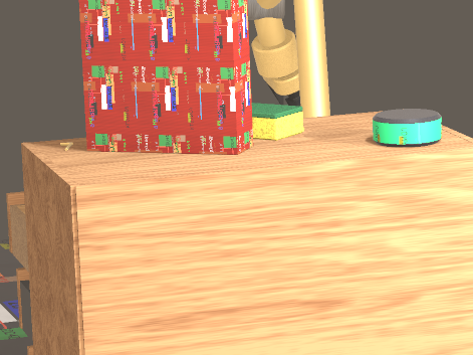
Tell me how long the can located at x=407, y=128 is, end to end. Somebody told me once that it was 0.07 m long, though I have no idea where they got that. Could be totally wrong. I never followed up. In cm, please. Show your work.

Distance ~ 286.8 cm
Edge pixels: (373, 128), (441, 128)
Size in the image = 441 - 373 = 68 px
Focal length ~ 2340 px
Physical size = distance * size in the image / focal length = 286.8 * 68 / 2340 = 8.3 cm
